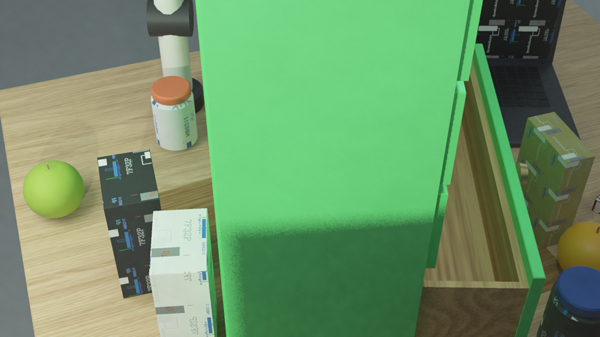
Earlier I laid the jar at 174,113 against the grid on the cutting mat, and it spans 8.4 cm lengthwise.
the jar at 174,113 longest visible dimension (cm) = 8.4
